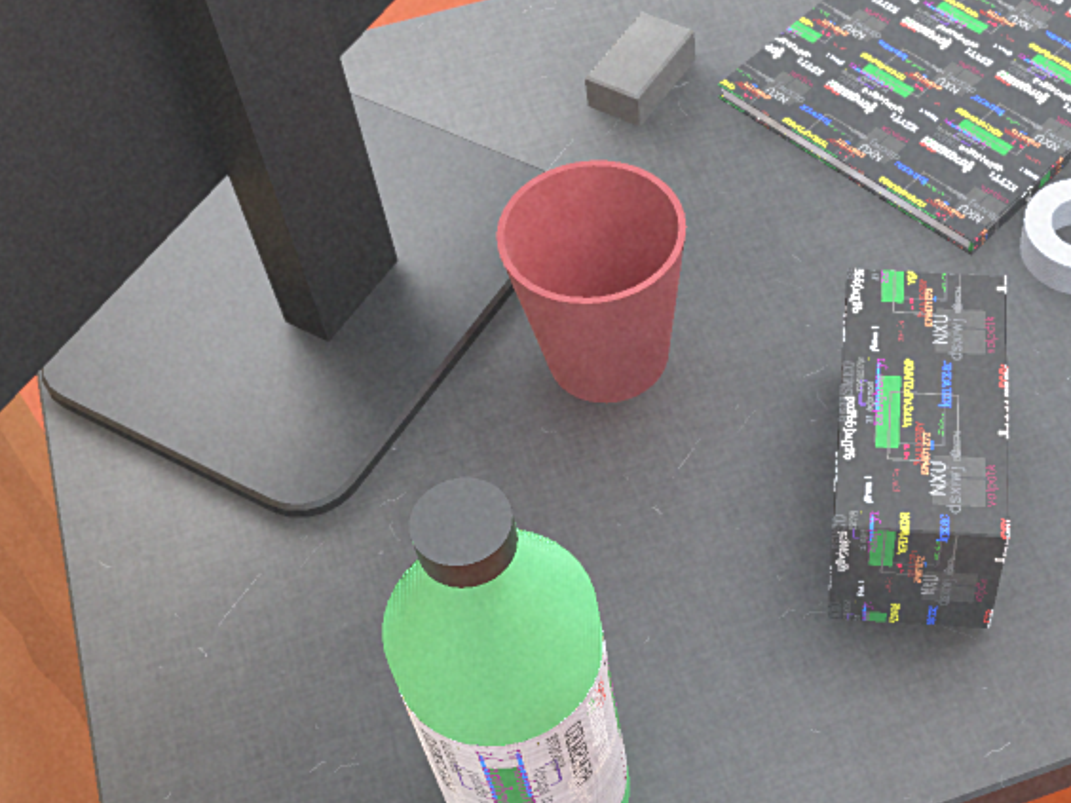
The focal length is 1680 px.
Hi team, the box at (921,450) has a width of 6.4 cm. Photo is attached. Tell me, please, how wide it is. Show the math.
Actual size = 6.4 cm (from the question)
There's nothing to calculate: the width is 6.4 cm.
